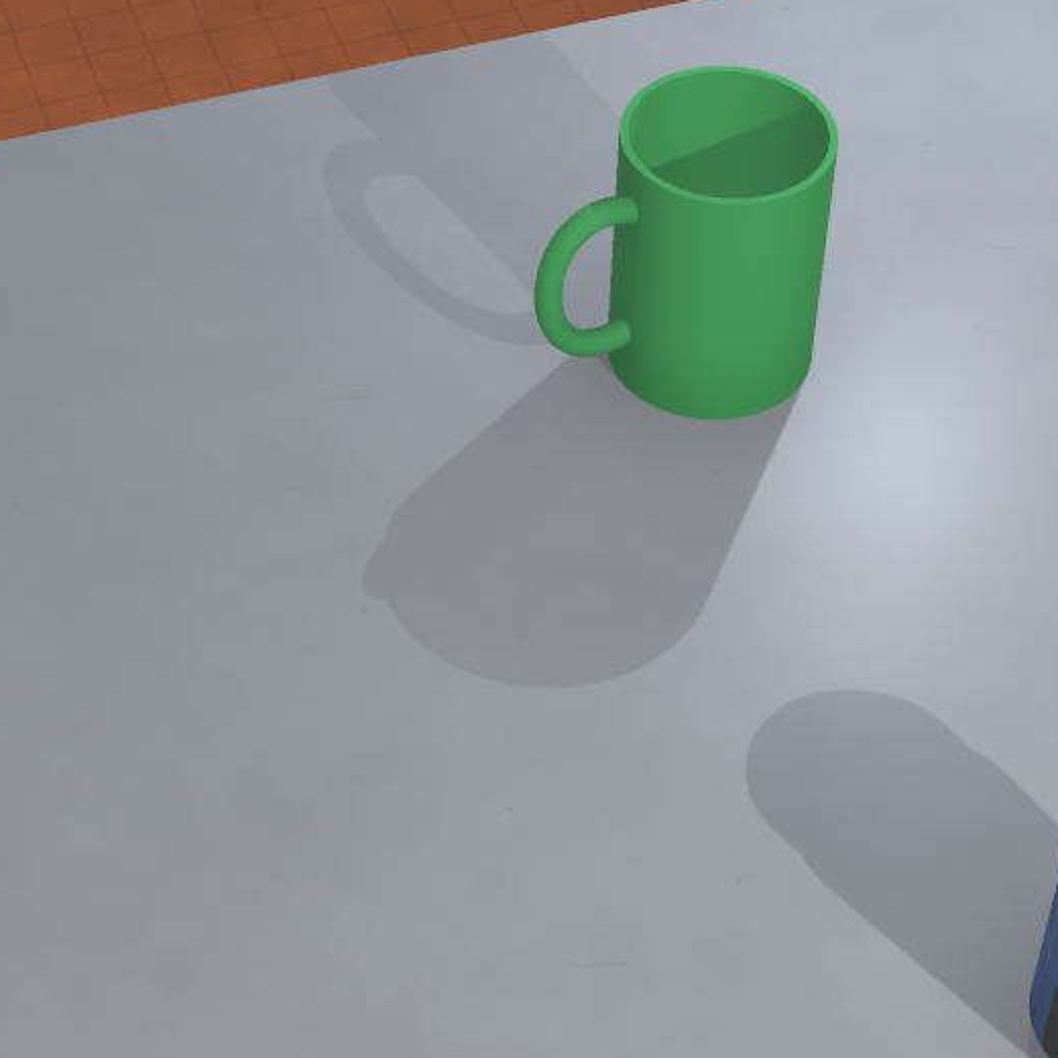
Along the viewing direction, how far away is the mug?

around 42 inches

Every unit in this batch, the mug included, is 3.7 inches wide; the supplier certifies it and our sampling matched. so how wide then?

3.7 inches

